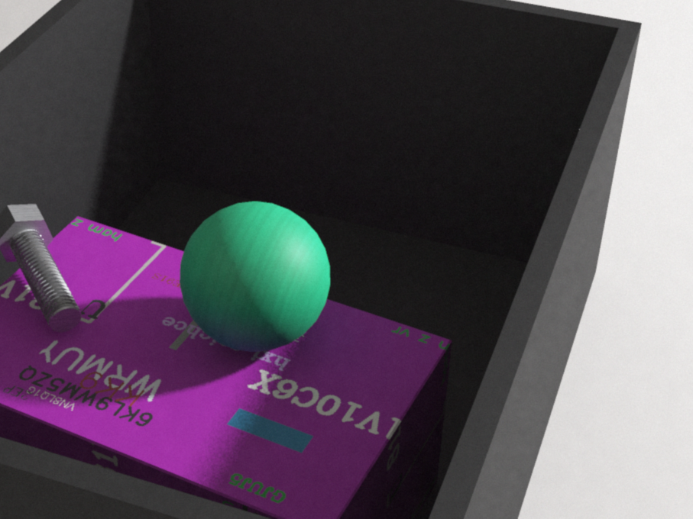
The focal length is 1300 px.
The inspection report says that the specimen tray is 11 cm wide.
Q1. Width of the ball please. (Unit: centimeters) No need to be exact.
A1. Approximately 7 cm.

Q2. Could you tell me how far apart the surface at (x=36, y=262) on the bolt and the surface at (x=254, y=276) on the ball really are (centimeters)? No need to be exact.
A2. Approximately 12 cm.

